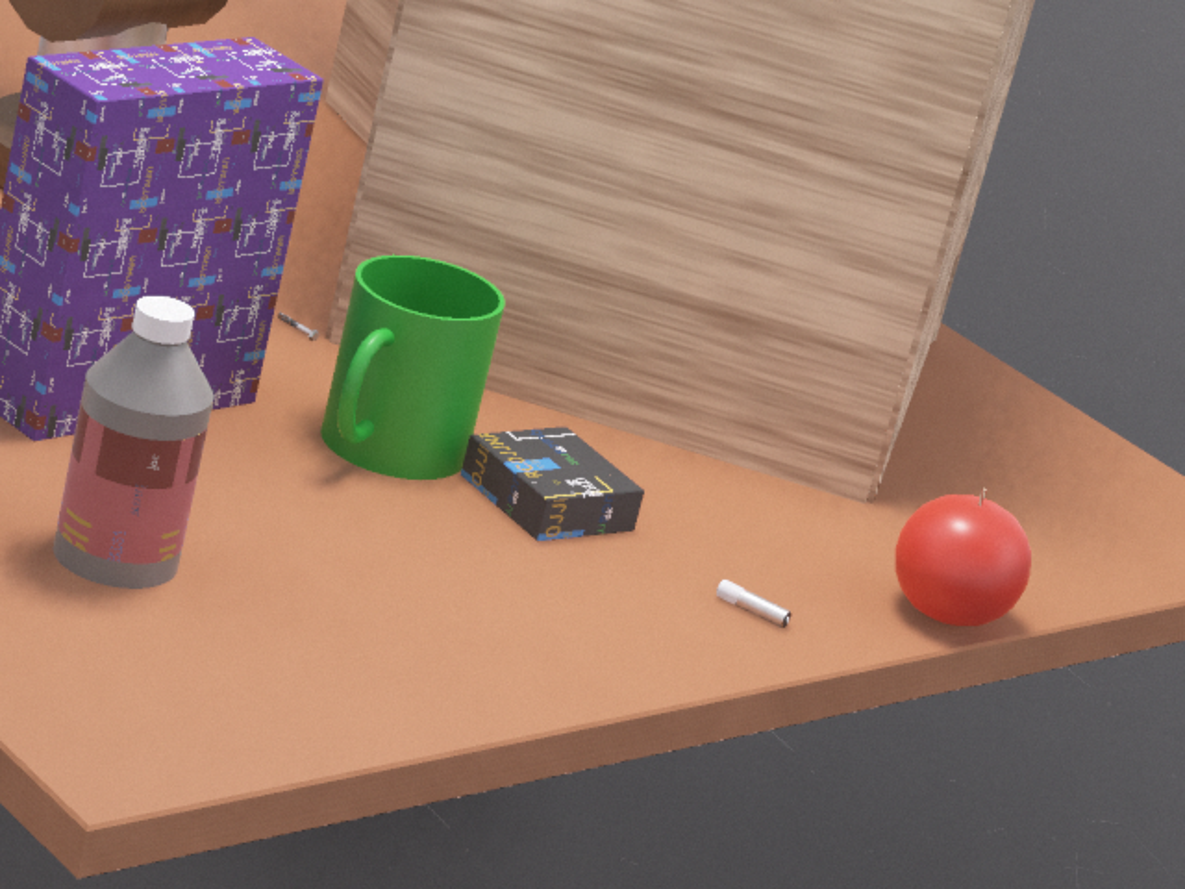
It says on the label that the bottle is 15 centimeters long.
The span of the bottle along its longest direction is 15 centimeters.
